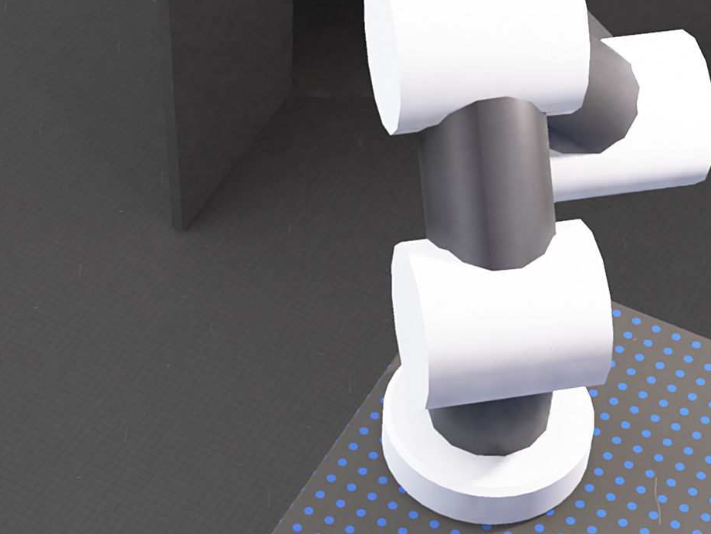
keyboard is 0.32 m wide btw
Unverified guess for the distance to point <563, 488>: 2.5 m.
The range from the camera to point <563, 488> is 1.18 m.
